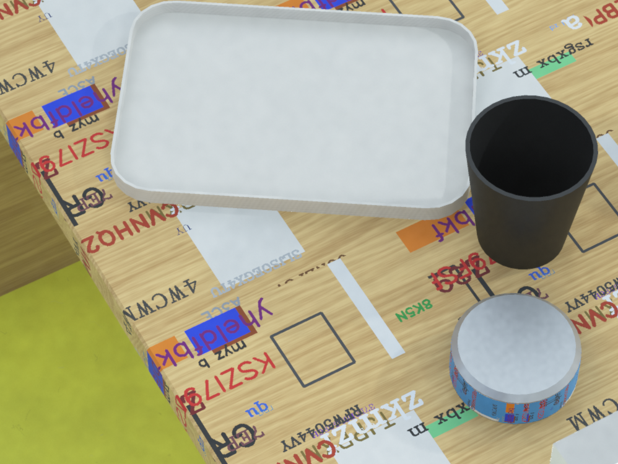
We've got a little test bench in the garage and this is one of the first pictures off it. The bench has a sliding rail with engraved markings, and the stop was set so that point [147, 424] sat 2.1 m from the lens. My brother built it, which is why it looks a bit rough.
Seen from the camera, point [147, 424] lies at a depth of 2.1 m.
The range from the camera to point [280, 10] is 1.5 m.
